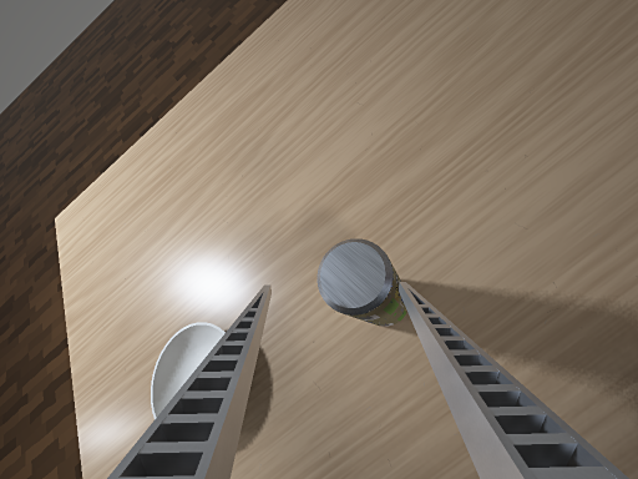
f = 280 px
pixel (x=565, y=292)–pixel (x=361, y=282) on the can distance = 204 mm
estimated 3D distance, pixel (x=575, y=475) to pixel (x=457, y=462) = 218 mm
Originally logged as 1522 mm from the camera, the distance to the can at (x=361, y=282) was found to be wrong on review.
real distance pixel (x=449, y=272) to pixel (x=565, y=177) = 147 mm
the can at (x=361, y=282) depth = 182 mm
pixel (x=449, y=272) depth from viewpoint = 289 mm
